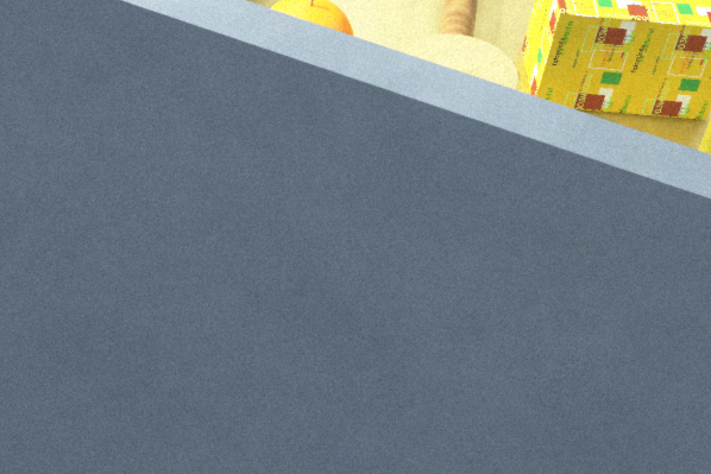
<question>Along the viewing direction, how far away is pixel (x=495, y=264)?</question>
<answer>17.7 inches</answer>
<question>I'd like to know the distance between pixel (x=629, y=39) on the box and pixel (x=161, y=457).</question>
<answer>21.4 inches</answer>
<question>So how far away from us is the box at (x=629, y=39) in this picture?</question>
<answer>39.1 inches</answer>
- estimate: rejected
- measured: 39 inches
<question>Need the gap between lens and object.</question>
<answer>39 inches</answer>
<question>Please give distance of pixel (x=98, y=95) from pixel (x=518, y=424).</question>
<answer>7 inches</answer>
